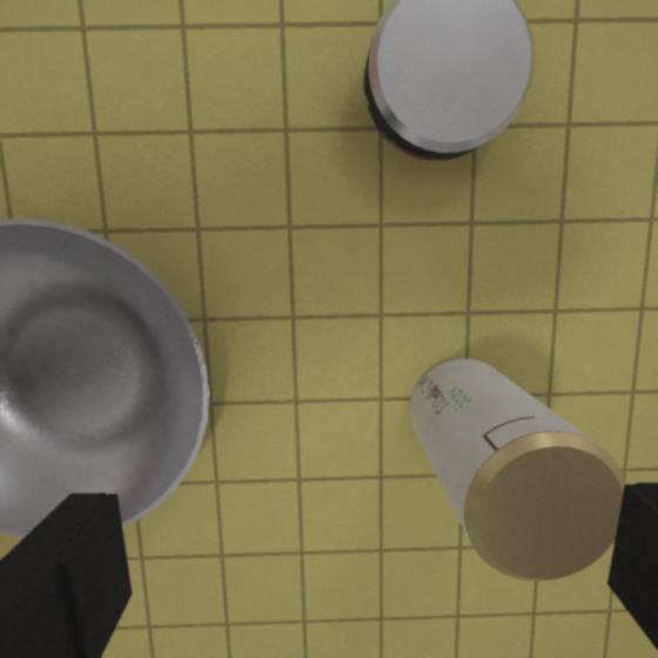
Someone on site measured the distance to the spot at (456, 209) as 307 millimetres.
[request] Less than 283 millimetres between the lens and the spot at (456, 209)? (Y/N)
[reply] N
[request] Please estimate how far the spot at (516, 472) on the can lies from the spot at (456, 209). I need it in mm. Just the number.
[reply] 180
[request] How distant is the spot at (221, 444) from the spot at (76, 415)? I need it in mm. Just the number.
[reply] 103
